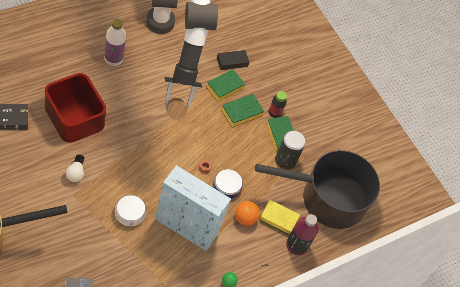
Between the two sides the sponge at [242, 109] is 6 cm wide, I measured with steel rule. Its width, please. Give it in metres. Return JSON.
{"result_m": 0.06}

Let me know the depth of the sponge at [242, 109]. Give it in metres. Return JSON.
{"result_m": 2.1}

